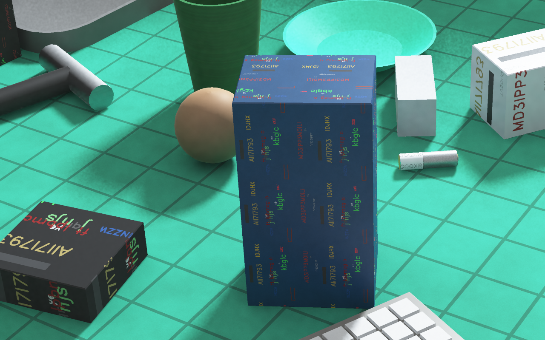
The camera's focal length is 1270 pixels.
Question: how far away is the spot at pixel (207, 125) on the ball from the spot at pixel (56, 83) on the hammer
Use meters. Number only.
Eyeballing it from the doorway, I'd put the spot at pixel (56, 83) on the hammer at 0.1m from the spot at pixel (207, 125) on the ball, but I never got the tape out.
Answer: 0.215

